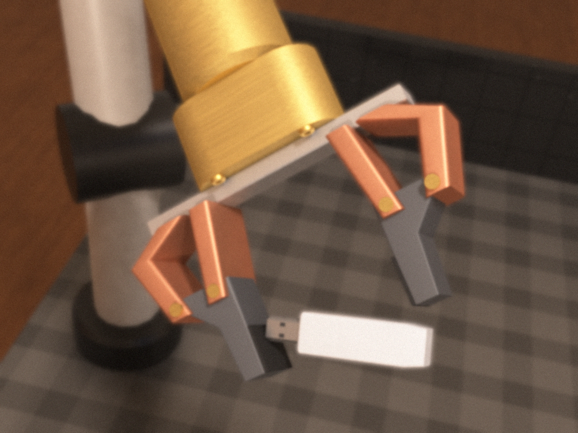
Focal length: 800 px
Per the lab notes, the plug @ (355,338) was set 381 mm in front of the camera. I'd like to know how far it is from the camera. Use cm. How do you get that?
Depth: about 38.1 cm (your figure)
No estimate is needed, so the answer is 38.1 cm.
